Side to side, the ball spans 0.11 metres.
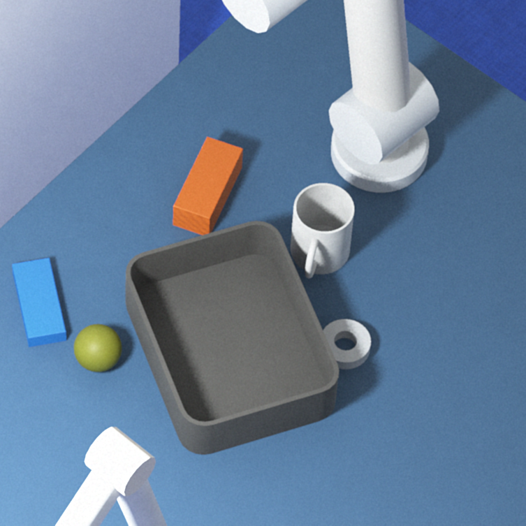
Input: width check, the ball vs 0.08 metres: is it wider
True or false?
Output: true
